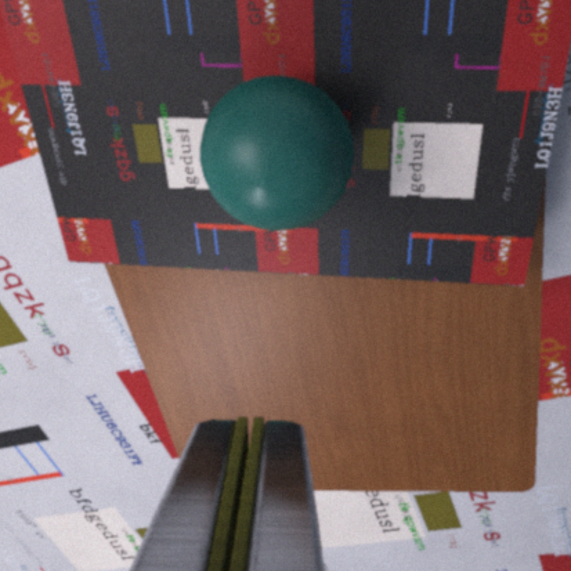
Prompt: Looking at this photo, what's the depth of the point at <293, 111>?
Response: 18.6 centimeters

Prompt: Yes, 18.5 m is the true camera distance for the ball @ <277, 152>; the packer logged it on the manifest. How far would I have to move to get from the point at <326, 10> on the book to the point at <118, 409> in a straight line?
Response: 29.2 centimeters

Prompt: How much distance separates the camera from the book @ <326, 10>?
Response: 20.8 centimeters

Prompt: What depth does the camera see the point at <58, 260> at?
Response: 33.6 centimeters

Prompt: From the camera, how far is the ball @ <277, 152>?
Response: Roughly 18.5 centimeters. The 18.5 m figure must have the wrong number or unit.

